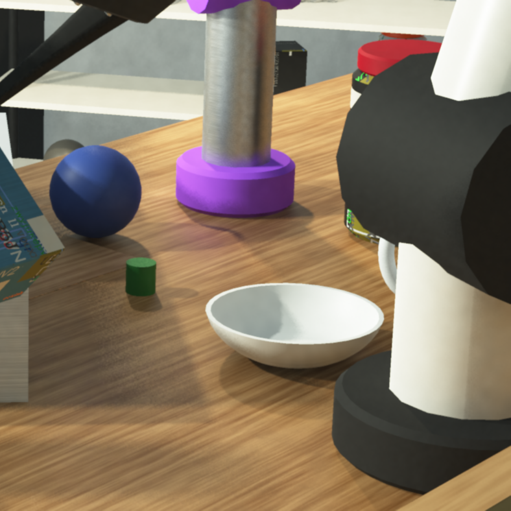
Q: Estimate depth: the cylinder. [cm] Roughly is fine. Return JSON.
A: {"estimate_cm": 133}
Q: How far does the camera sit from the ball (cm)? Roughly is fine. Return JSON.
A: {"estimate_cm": 141}
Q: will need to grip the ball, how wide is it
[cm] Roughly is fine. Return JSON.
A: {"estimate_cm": 6}
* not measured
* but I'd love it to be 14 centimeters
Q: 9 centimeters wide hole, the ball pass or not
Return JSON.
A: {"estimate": true}
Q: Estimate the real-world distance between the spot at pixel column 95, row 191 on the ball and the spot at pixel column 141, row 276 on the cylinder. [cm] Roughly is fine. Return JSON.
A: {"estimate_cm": 11}
